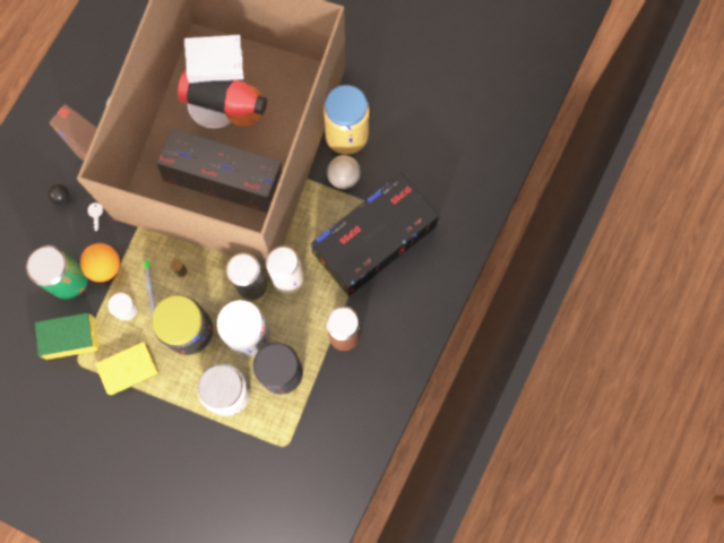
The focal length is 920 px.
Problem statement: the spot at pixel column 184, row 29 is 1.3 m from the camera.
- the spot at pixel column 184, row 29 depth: 1.3 m
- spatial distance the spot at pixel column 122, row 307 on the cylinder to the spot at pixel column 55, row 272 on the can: 0.1 m
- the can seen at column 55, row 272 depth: 1.1 m
